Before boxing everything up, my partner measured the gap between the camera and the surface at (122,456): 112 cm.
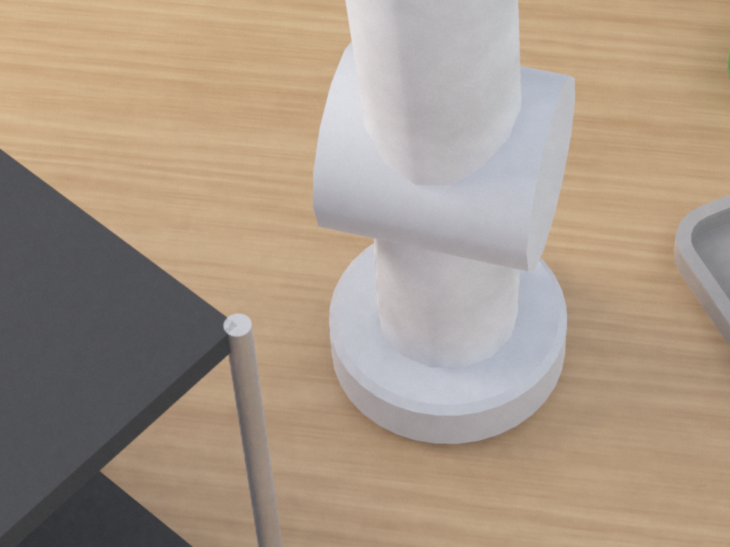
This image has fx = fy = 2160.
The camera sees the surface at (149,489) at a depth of 111 cm.
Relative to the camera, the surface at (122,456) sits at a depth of 112 cm.
